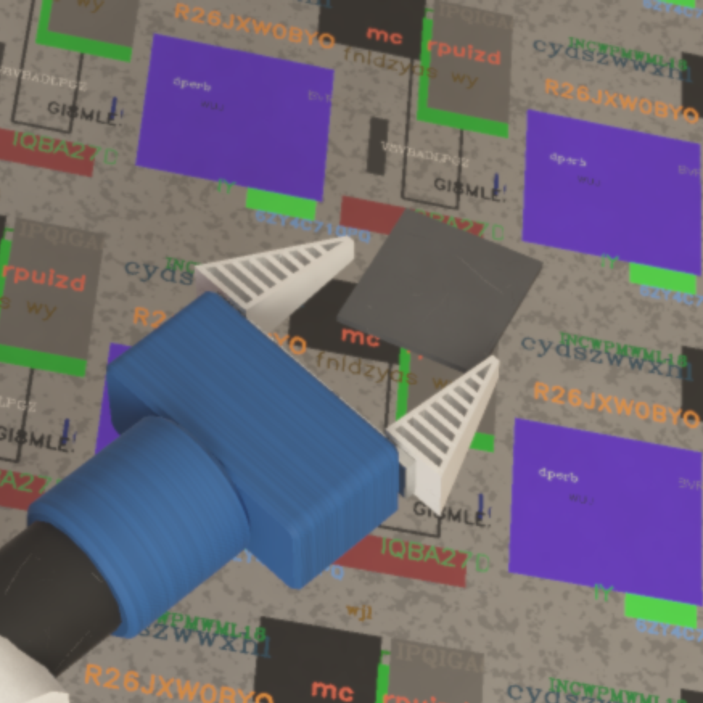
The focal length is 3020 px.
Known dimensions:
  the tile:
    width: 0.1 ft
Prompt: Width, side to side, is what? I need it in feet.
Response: 0.1

